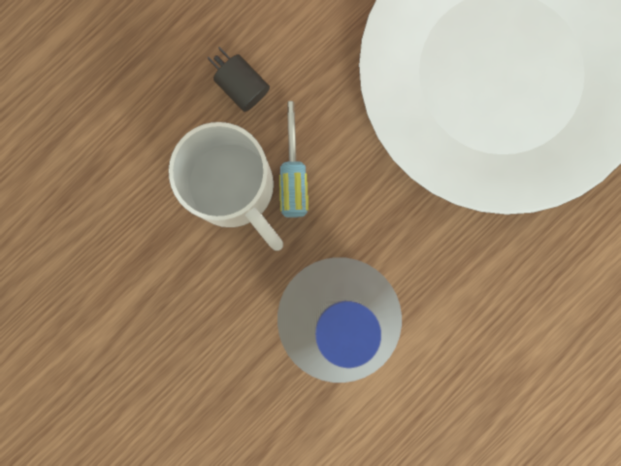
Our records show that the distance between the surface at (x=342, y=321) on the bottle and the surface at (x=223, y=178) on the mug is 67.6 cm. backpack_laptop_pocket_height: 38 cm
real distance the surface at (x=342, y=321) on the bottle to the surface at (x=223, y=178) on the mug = 67.6 cm
